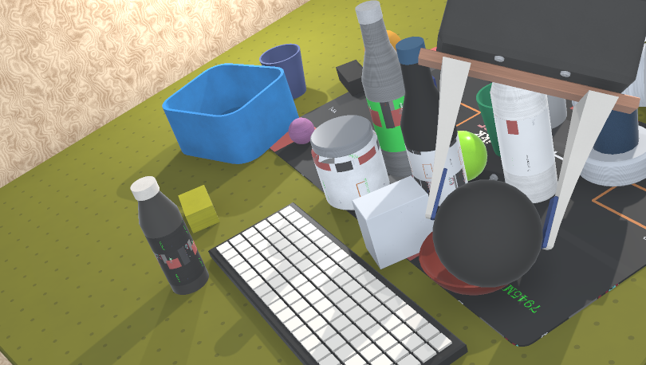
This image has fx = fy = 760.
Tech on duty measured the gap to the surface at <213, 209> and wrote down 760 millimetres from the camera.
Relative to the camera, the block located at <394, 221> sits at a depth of 619 millimetres.
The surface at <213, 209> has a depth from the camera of 760 millimetres.
